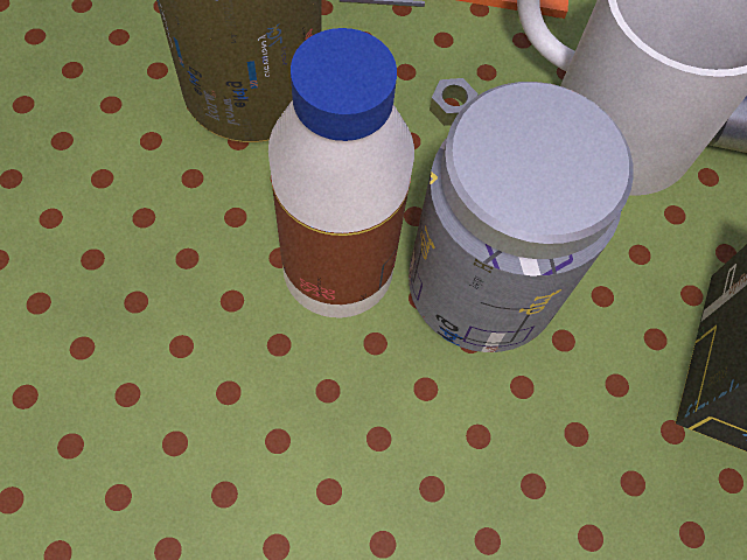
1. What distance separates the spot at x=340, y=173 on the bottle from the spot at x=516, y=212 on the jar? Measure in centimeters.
5.5 centimetres
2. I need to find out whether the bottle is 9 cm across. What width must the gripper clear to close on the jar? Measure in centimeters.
That'd be about 6.1 centimetres.
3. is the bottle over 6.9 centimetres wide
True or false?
False.
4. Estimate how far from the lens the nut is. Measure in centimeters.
I'd estimate 37.8 centimetres.
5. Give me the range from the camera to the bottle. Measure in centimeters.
Close to 23.9 centimetres.
